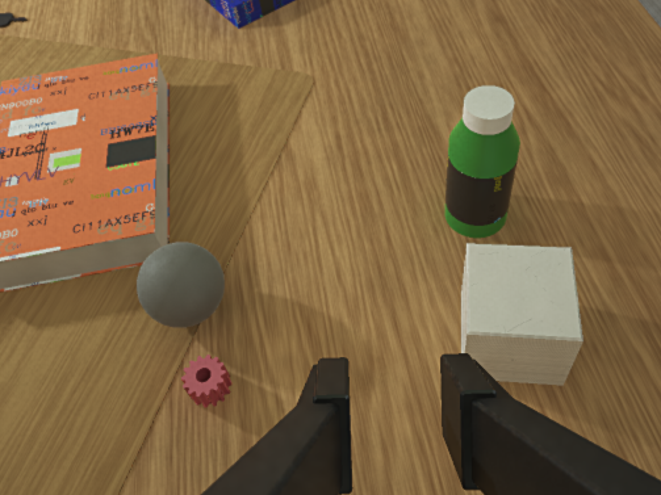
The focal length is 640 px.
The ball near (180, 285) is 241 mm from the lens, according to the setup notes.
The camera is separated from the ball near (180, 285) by 241 mm.
